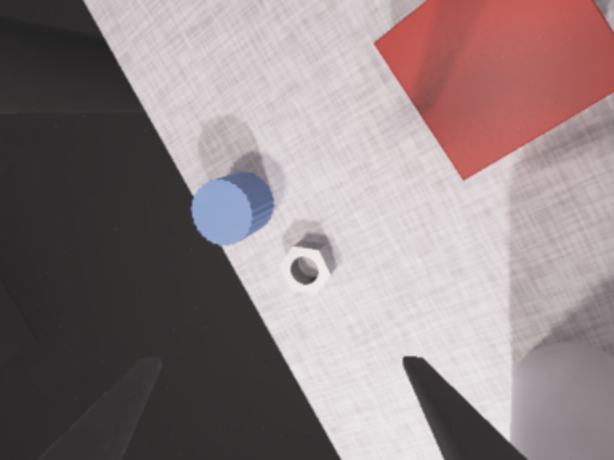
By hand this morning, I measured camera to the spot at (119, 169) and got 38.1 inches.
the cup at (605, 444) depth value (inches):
4.4
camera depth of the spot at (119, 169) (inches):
38.1
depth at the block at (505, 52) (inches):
4.6
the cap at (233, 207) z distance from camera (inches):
7
